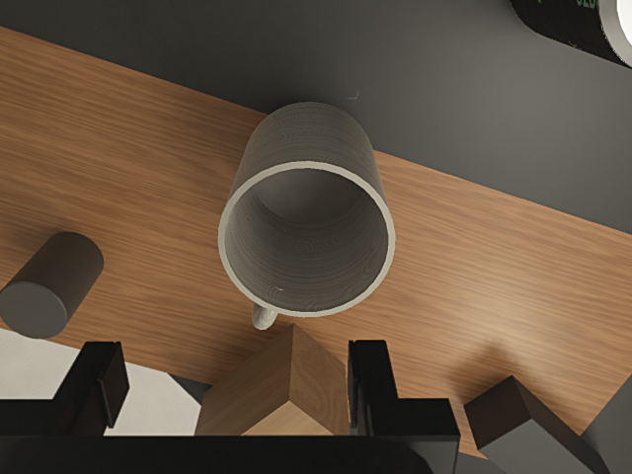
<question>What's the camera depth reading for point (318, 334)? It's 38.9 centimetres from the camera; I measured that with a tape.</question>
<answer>Depth: 38.9 centimetres.</answer>
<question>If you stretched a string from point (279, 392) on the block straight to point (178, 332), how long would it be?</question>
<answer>Straight line: 10.1 centimetres.</answer>
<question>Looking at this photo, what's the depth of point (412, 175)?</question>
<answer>The camera is 33.2 centimetres from point (412, 175).</answer>
